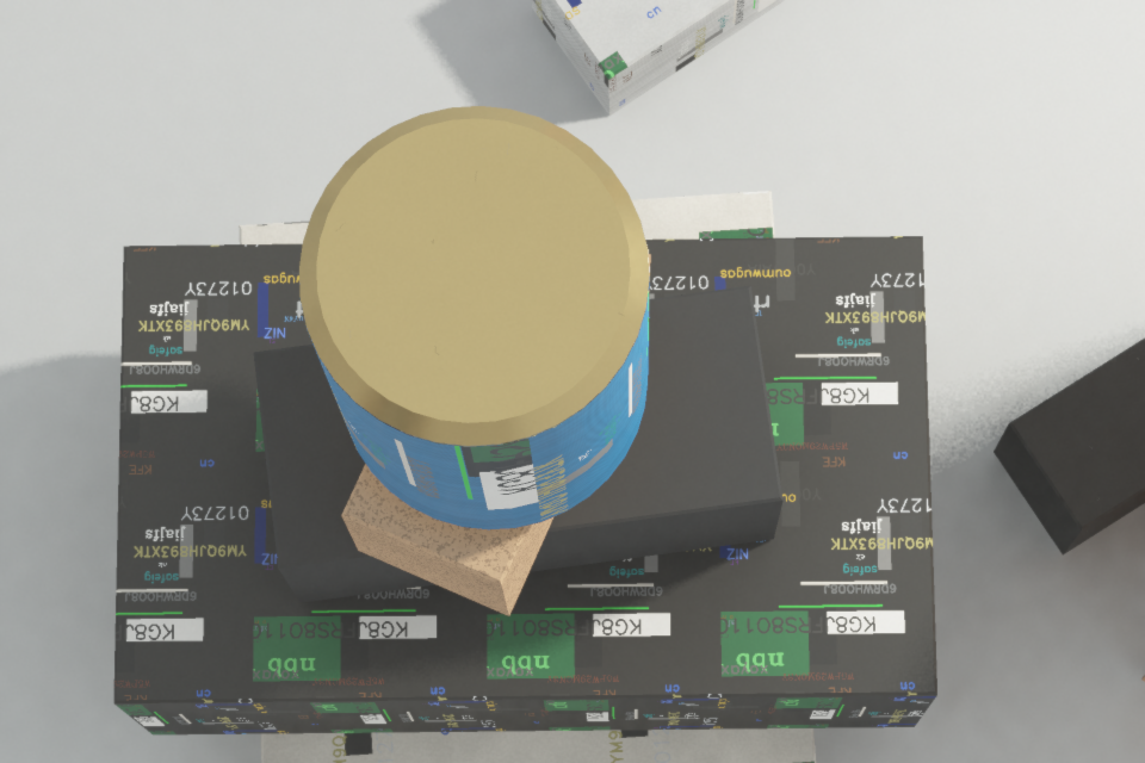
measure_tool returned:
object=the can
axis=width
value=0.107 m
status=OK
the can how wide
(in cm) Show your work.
Physical size = 10.7 cm, as given
No estimate is needed, so the answer is 10.7 cm.
